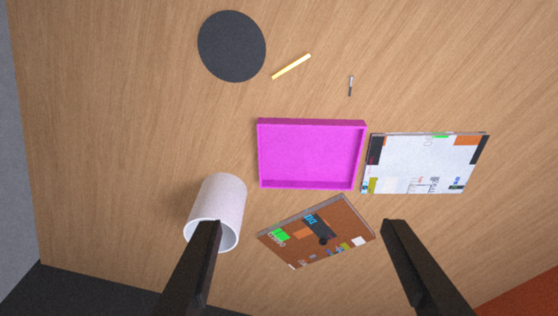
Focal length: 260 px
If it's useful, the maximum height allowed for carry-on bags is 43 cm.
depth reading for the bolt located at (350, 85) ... 39 cm.
